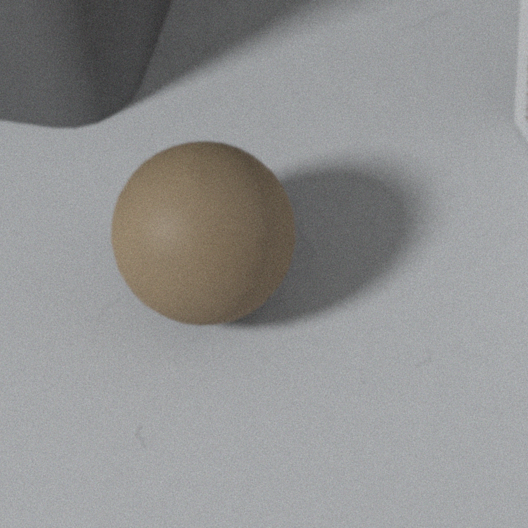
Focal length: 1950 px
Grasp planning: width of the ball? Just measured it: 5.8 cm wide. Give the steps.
Real size ≈ 5.8 cm (from the question)
Answer: 5.8 cm
